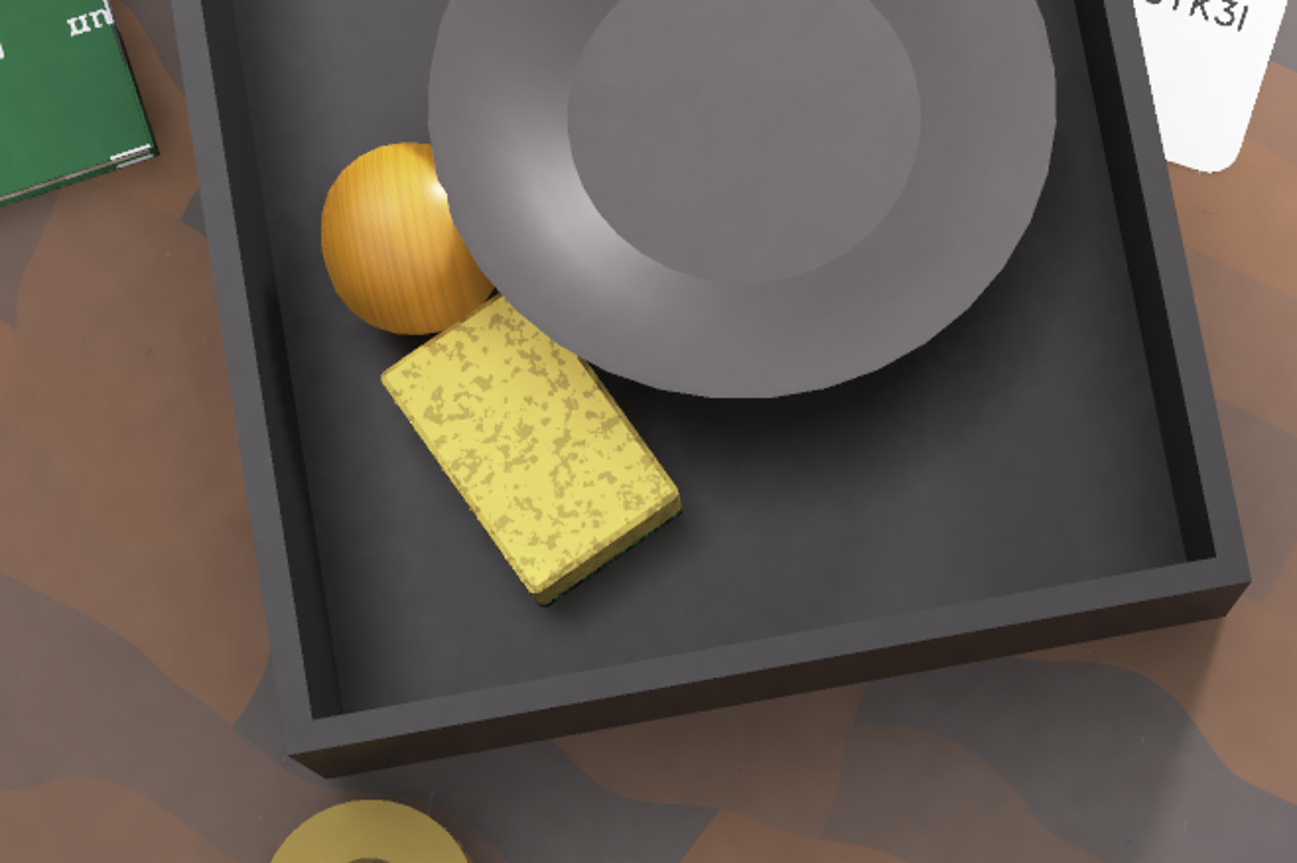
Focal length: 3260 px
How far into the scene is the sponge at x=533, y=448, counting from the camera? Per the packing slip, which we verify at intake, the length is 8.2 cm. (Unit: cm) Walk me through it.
Actual span = 8.2 cm (from the question)
Opposite edges: (452, 326), (615, 558)
Span in pixels = √((615 - 452)² + (558 - 326)²) = 284 px
Depth = focal length · actual span / span in pixels = 3260 · 8.2 / 284 = 94.1 cm
